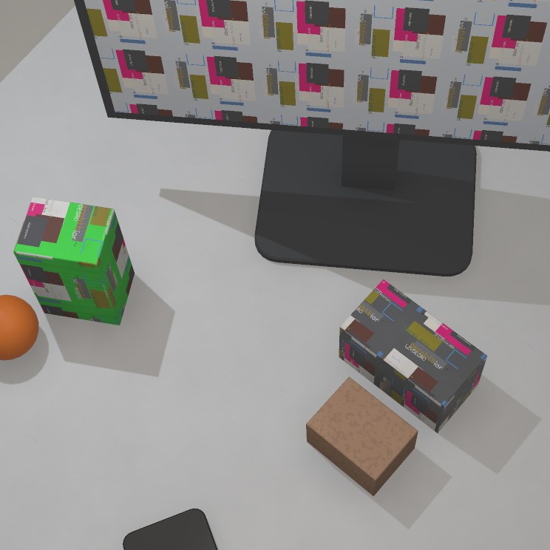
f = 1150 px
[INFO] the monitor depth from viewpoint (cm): 102
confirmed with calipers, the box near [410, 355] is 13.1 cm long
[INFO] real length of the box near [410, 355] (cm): 13.1
